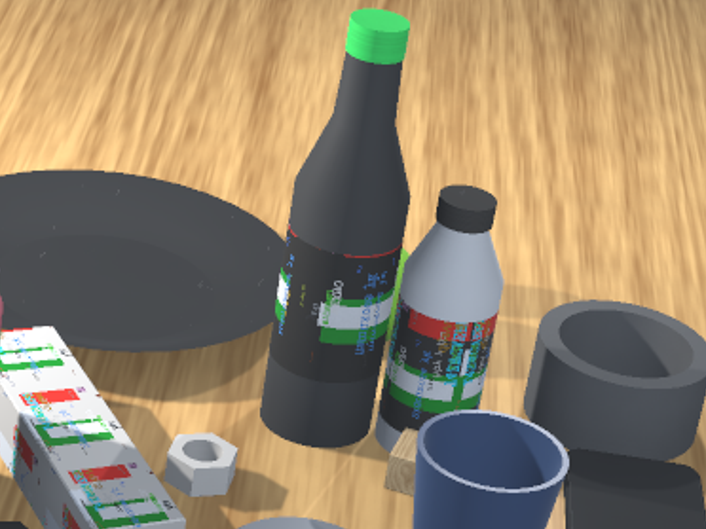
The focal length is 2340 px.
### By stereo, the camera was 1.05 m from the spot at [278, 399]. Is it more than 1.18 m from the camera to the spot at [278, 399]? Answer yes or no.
no

